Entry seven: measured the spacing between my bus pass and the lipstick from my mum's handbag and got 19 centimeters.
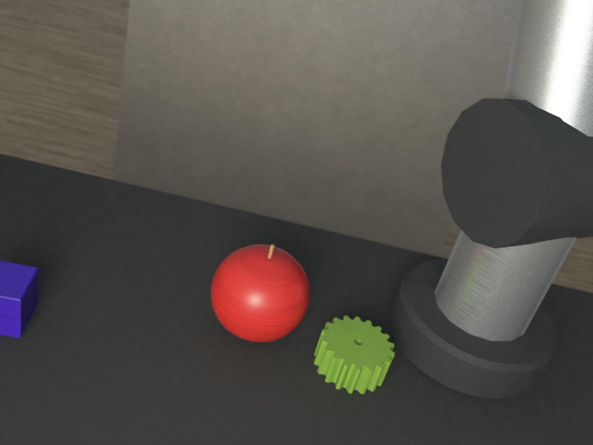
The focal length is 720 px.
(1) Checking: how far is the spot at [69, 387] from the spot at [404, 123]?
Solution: 128.2 centimeters
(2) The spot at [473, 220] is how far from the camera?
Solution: 45.9 centimeters
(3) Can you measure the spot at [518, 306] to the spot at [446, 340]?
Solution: 5.4 centimeters
